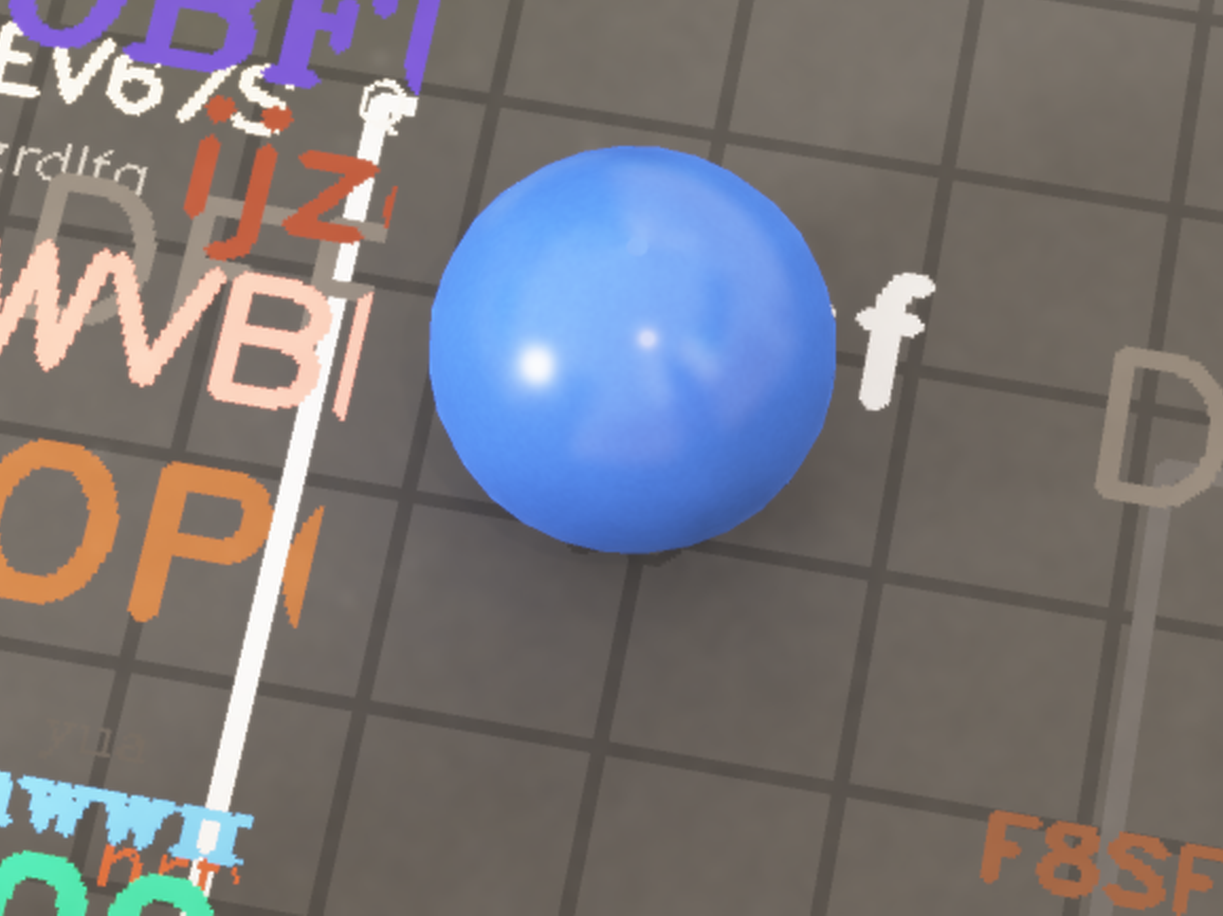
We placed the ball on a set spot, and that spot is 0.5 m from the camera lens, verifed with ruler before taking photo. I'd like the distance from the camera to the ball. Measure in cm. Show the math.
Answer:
Distance = 50.0 cm (as stated)
So the depth is 50.0 cm.
